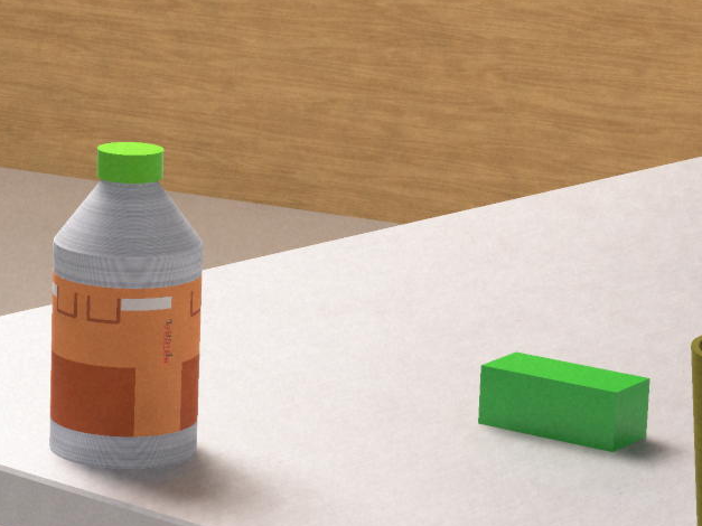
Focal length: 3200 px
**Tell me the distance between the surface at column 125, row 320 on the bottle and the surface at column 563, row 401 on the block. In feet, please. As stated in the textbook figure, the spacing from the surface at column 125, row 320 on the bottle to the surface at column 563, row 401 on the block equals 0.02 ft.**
About 0.7 ft, going by the photo. Is 0.02 ft a typo?

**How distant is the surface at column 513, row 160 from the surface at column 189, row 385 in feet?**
approx. 13.5 ft

